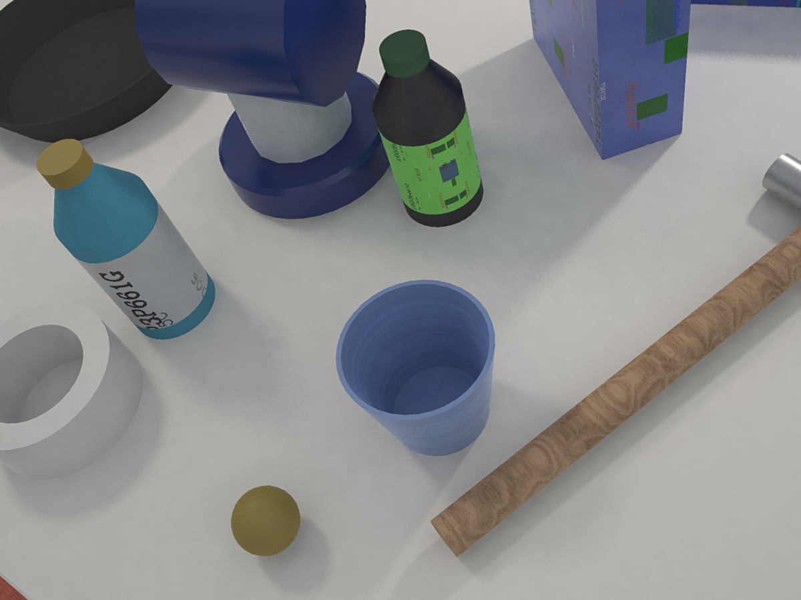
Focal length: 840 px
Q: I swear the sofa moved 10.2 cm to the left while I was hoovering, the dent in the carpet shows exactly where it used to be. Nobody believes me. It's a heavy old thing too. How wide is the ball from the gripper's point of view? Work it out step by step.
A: Distance from the camera ≈ 48.5 cm
Edges: (231, 521), (300, 521)
Size in the image = 300 - 231 = 69 px
Physical size = distance from the camera × size in the image / focal length = 48.5 × 69 / 840 = 4.0 cm
